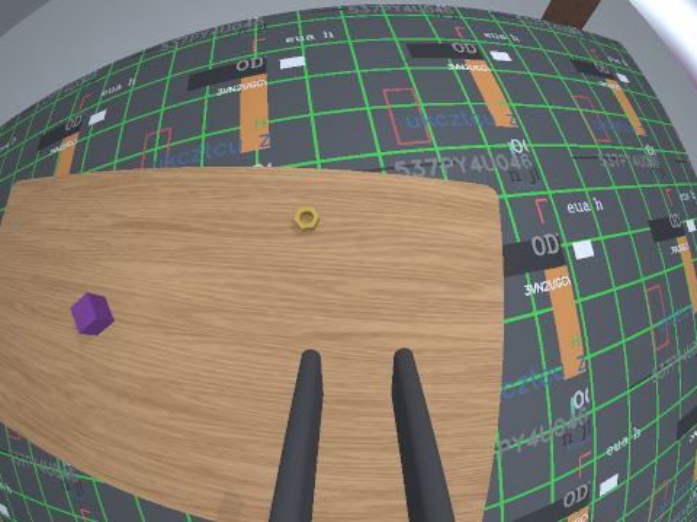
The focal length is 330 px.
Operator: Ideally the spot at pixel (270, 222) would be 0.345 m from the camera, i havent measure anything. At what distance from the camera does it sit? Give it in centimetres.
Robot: 28.8 cm
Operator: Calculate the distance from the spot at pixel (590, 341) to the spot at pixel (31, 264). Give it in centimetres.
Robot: 65.1 cm
